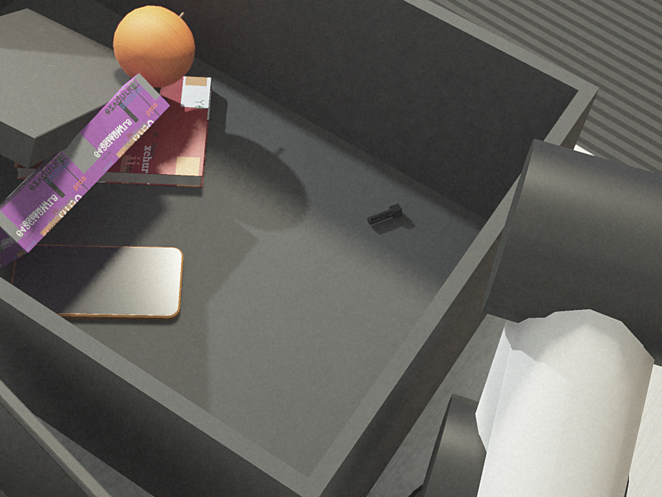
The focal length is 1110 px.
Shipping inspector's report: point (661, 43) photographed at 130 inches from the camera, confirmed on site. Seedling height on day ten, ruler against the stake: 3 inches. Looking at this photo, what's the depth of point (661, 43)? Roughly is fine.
130 inches
